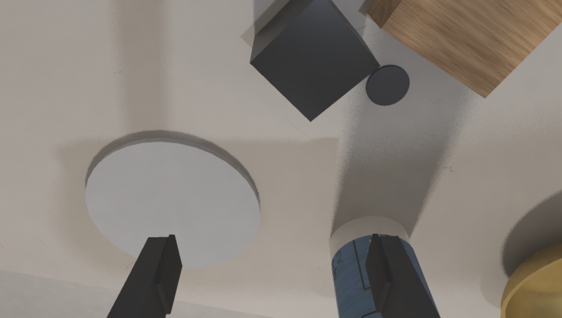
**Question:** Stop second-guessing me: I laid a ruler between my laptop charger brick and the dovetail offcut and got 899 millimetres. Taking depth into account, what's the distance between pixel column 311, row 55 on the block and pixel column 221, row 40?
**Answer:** approximately 50 millimetres

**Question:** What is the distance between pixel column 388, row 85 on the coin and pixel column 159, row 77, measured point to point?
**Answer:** approximately 106 millimetres

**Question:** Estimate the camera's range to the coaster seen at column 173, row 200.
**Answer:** approximately 204 millimetres

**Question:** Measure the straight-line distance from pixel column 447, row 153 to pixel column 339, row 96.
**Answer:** approximately 90 millimetres

